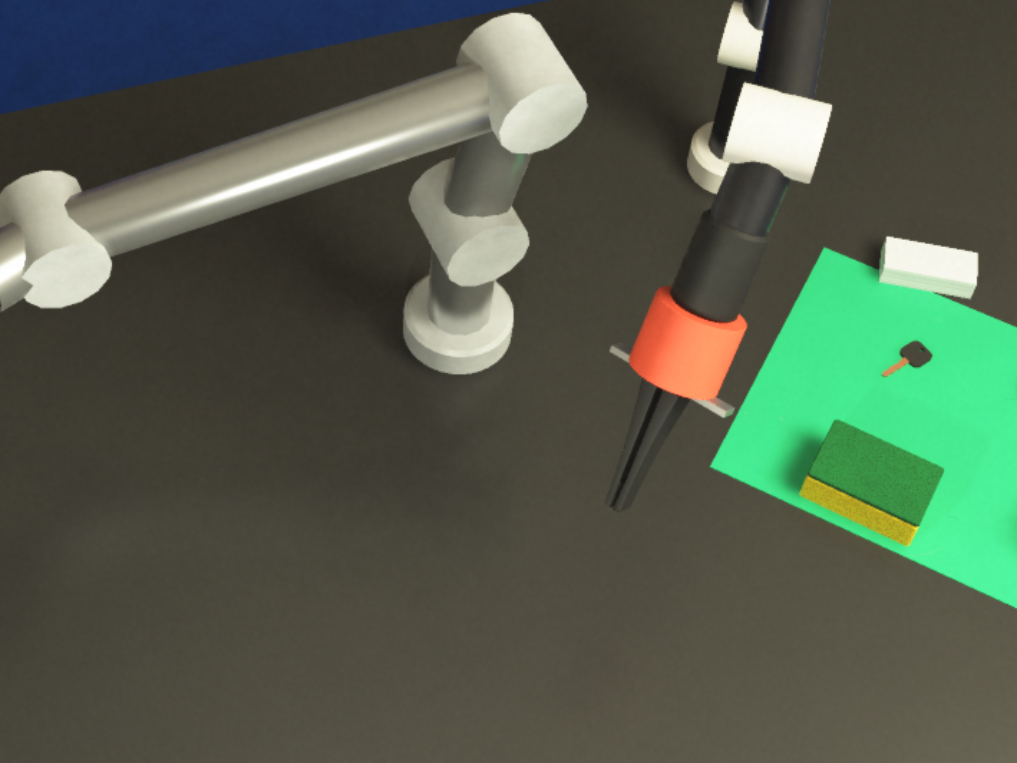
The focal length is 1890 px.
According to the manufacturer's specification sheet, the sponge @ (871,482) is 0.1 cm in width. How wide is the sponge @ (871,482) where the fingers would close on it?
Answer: I think there's been a mix-up: it looks like 0.1 metres, not 0.1 cm.
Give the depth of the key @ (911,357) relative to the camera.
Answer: Maybe 1.71 metres.
